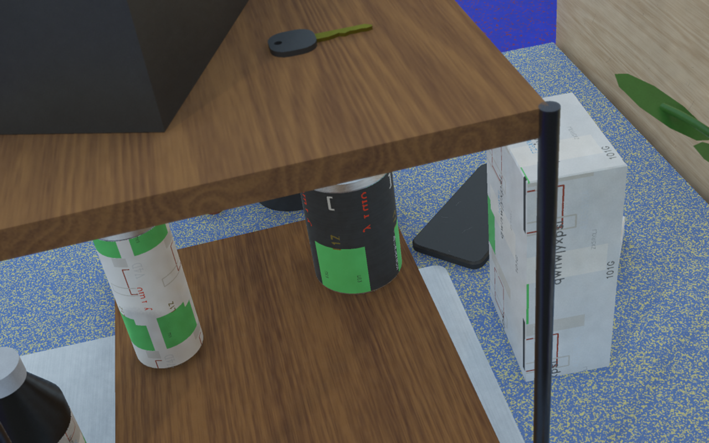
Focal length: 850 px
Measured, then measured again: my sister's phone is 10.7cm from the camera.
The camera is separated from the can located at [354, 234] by 65.5cm.
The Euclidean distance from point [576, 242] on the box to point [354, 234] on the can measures 17.9cm.
